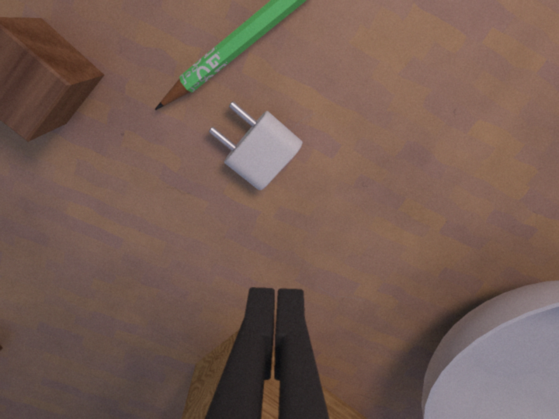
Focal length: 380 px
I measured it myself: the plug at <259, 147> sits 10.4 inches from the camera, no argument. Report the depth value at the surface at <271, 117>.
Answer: Roughly 10.3 inches
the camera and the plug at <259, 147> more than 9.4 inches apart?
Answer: Yes
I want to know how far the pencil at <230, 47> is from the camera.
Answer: Roughly 9.6 inches
